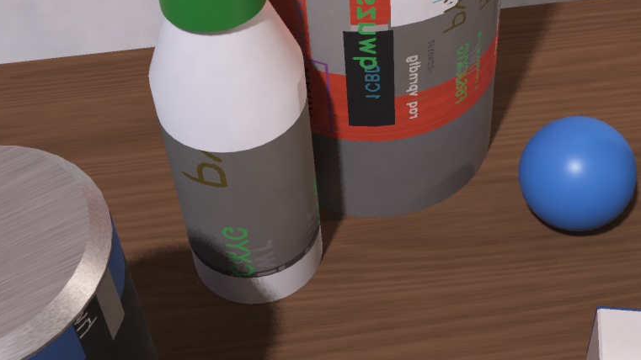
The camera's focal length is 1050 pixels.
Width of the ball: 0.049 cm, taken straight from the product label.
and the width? Roughly 3.9 cm. The 0.049 cm figure must have the wrong number or unit.
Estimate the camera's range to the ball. 34.4 cm
